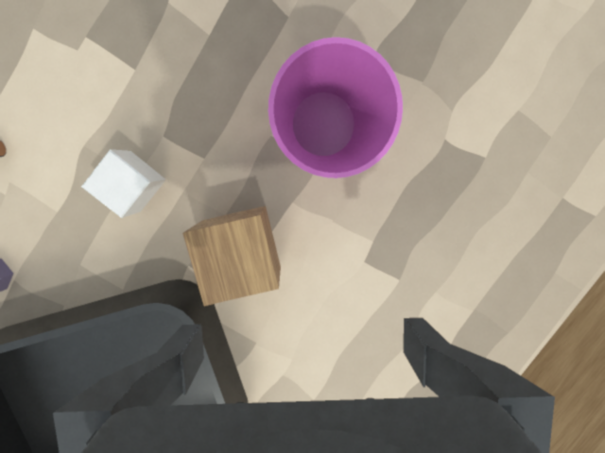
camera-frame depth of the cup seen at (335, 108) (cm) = 26.4
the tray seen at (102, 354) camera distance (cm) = 29.3
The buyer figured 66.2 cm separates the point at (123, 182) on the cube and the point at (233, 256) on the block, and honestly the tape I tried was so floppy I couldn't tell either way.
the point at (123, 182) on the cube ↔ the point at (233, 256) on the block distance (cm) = 9.2
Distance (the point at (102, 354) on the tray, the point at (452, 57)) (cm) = 36.9
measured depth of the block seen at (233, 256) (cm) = 23.2
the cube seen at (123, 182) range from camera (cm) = 23.9
